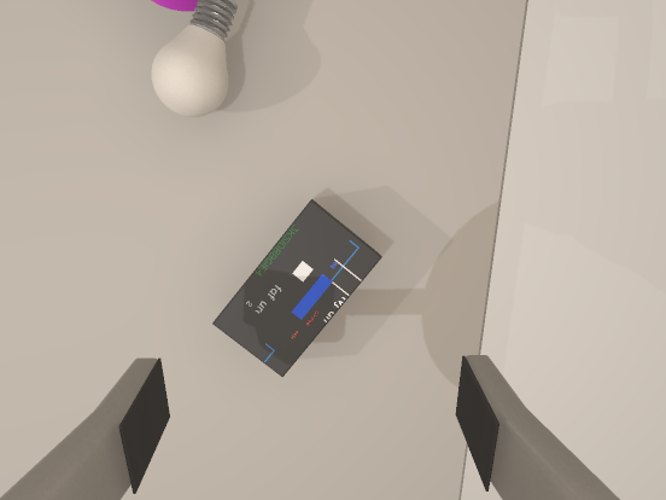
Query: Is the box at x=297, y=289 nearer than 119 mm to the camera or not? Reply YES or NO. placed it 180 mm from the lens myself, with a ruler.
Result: NO.
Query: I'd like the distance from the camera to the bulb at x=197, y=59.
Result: 161 mm.
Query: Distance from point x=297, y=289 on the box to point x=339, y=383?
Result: 55 mm.
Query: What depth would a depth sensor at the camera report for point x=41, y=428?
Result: 204 mm.
